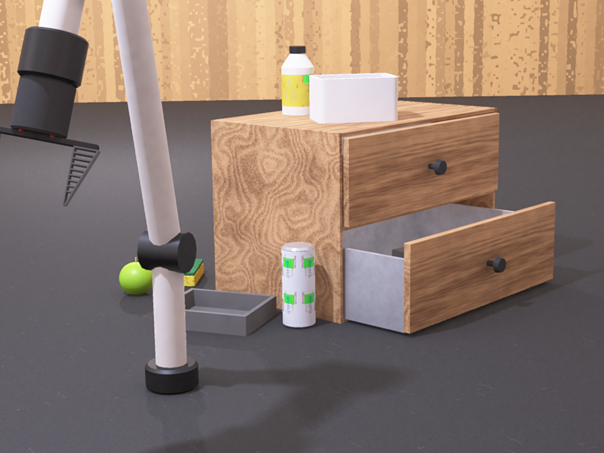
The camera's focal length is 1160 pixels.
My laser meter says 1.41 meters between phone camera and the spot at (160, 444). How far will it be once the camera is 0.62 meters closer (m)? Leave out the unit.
0.79
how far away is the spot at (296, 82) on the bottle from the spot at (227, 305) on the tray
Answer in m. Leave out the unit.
0.42
